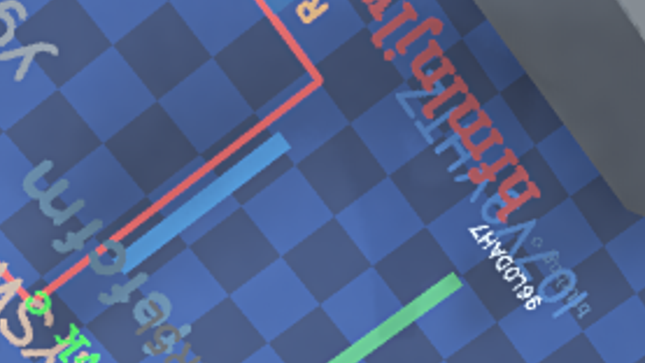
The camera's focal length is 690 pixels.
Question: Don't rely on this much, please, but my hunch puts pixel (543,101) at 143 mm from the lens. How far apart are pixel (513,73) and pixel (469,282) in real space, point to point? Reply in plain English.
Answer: Around 54 mm.

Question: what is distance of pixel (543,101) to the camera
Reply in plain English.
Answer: That's 182 mm.

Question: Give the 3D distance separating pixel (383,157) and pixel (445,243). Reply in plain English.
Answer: I'd say 28 mm.

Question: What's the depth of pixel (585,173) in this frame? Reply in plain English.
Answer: It's 188 mm away.

